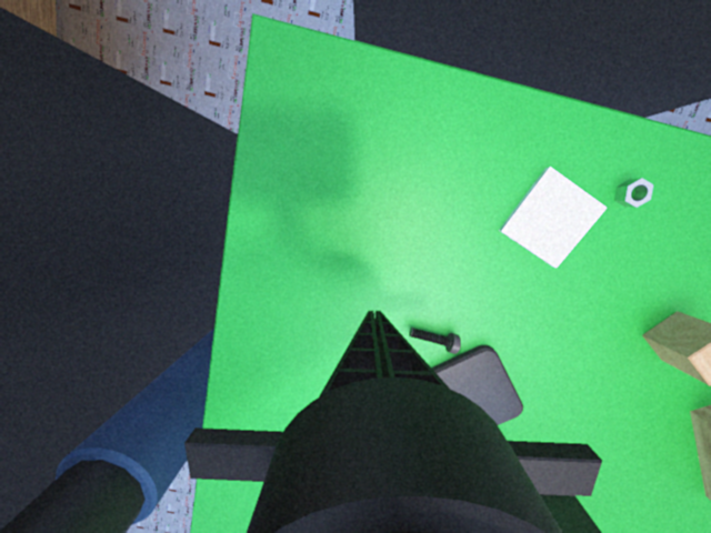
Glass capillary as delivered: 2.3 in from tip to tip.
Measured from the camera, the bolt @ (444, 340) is 8 in away.
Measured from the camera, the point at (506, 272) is 7.9 in away.
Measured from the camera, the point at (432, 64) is 6.7 in away.
